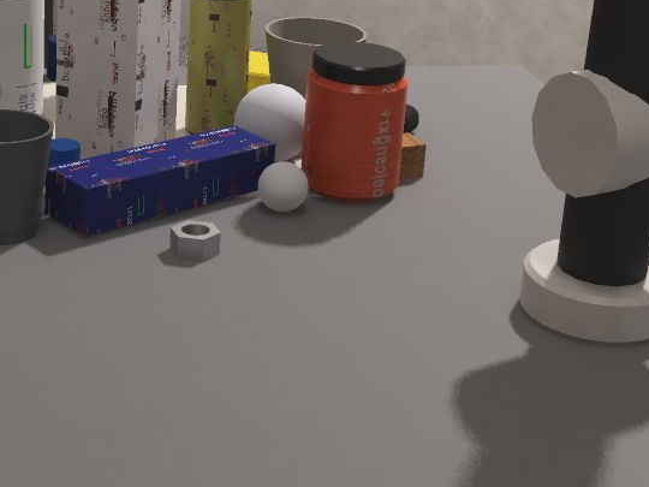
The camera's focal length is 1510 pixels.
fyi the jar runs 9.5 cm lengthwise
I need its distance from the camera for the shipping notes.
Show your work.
True size = 9.5 cm (given)
Edges: (348, 201), (360, 42)
Size in pixels = √((360 - 348)² + (201 - 42)²) = 159 px
Depth = focal length × true size / size in pixels = 1510 × 9.5 / 159 = 90.2 cm
